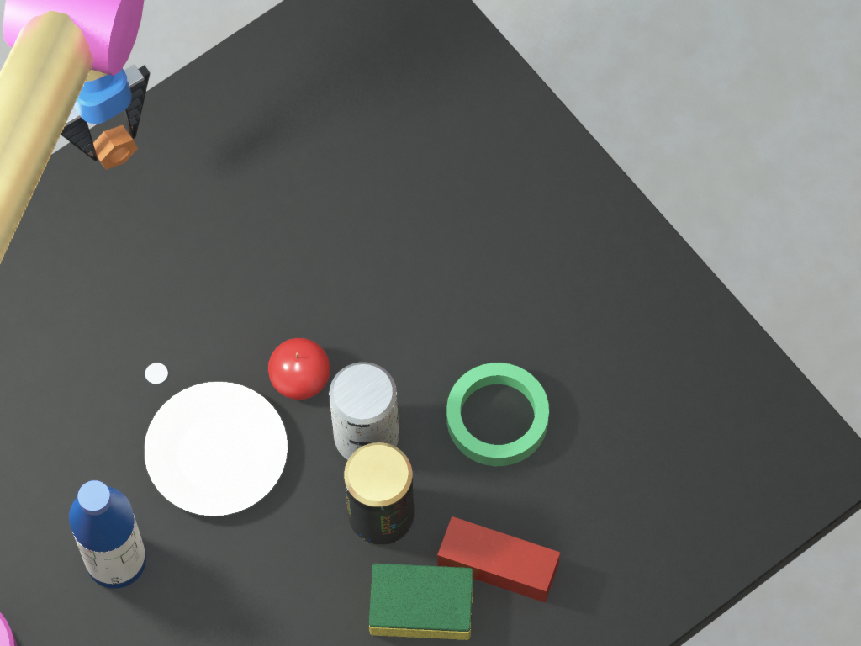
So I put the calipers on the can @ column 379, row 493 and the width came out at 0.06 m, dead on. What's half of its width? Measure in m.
0.03

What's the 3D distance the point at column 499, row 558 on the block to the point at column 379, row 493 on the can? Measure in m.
0.14

